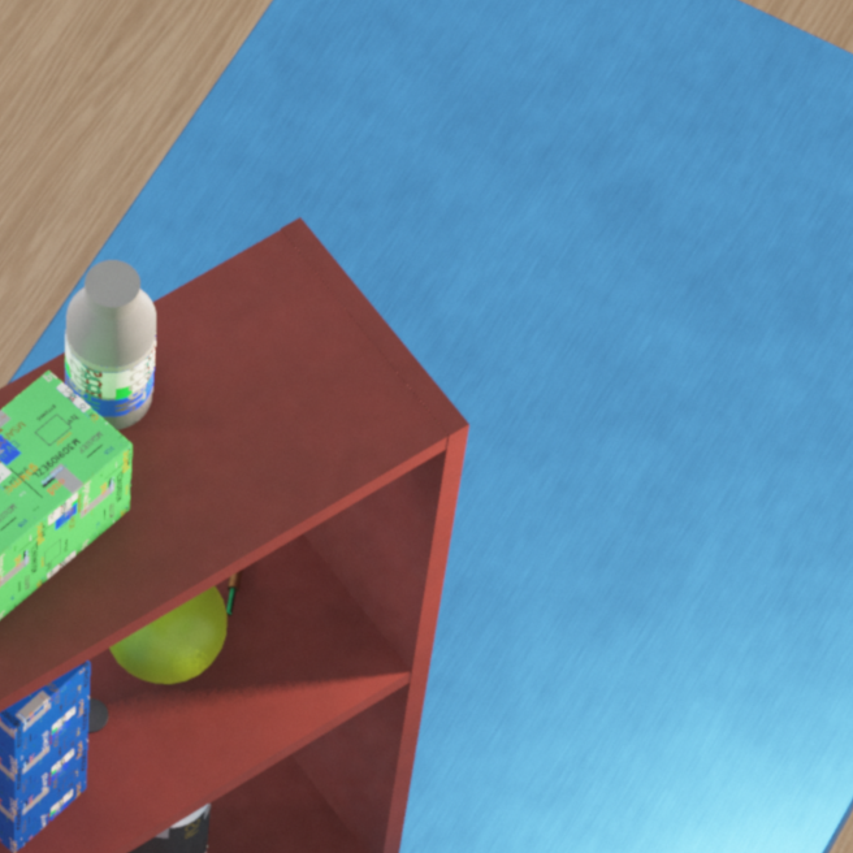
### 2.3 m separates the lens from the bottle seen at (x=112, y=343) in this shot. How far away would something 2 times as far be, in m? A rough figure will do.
4.6

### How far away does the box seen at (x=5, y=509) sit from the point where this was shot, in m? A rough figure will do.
2.3

